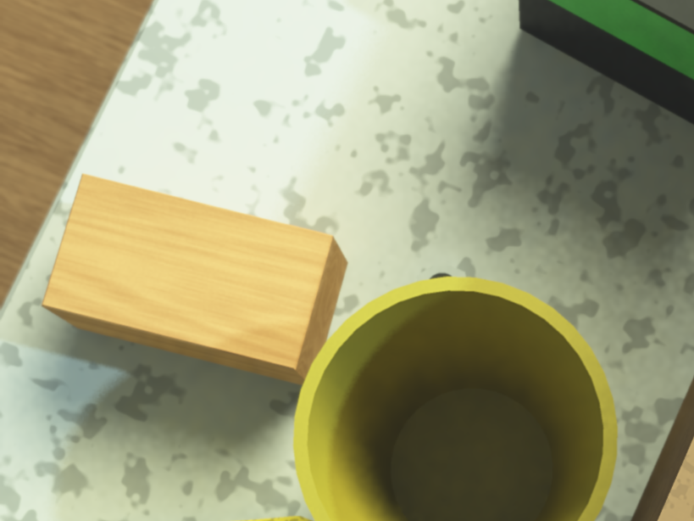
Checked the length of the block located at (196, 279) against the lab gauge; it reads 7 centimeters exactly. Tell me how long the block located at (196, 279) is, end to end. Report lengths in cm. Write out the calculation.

Actual span = 7.0 cm, as given
So the length is 7.0 cm.
